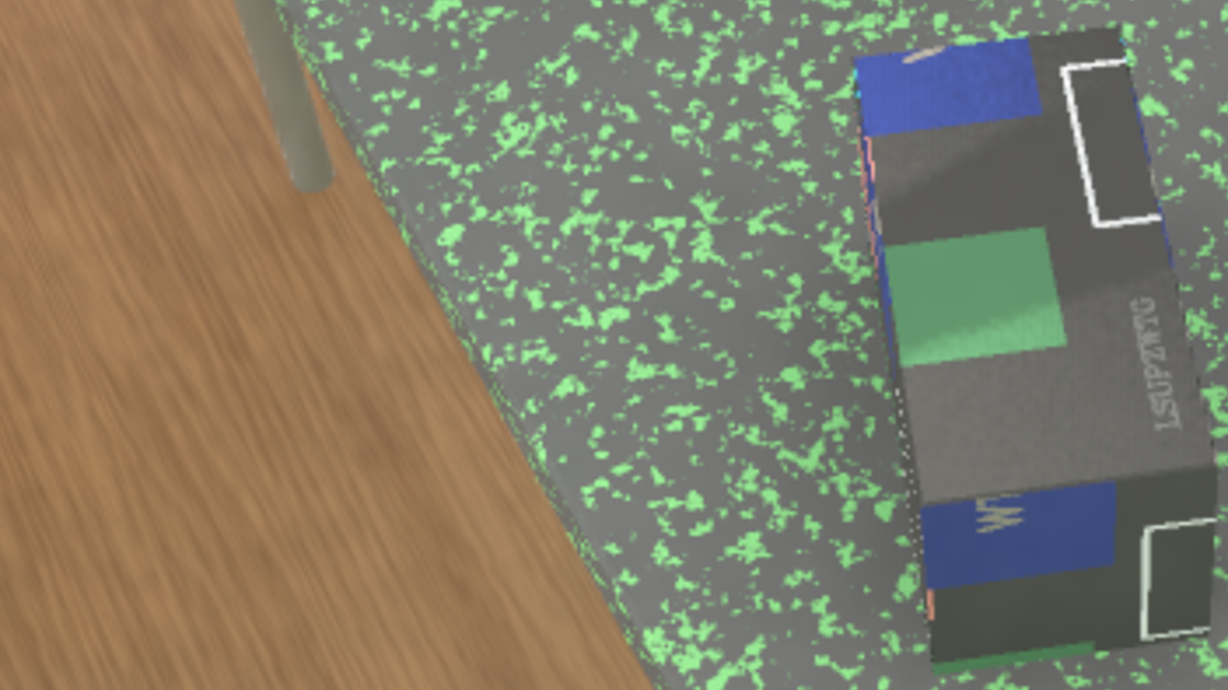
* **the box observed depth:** 74.8 centimeters
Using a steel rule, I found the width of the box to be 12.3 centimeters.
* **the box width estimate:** 12.3 centimeters
